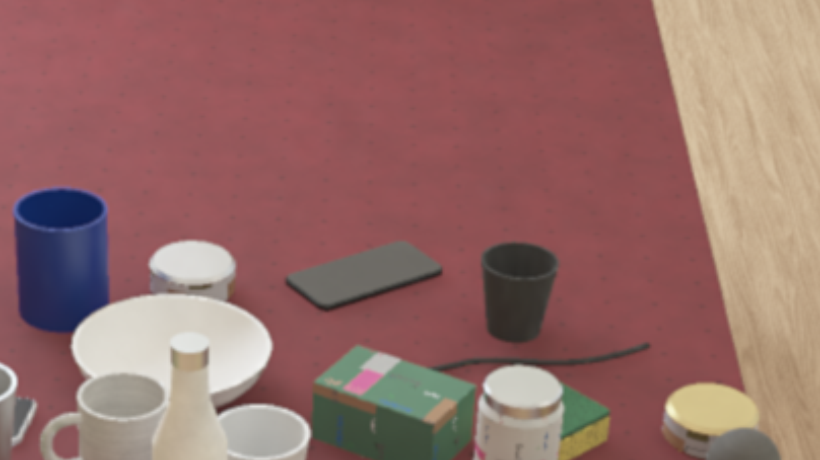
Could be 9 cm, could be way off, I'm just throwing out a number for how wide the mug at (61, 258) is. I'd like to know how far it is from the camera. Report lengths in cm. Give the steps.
Real span ≈ 8.6 cm
Edges: (17, 260), (108, 260)
Span in pixels = 108 - 17 = 91 px
Focal length ≈ 2250 px
Depth = focal length × real span / span in pixels = 2250 × 8.6 / 91 = 212.6 cm
